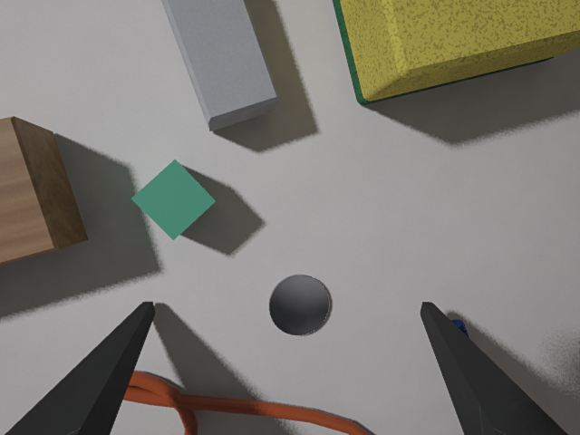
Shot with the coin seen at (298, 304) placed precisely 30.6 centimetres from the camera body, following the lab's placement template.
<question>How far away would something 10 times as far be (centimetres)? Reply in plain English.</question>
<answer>It works out to 306 centimetres.</answer>
